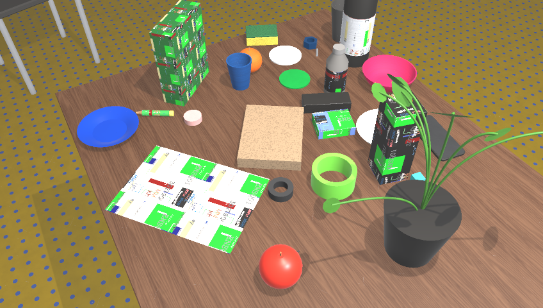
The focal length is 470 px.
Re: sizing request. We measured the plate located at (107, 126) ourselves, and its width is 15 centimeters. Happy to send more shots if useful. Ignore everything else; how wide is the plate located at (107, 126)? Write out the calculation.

Real size ≈ 15.0 cm (your figure)
There's nothing to calculate: the width is 15.0 cm.
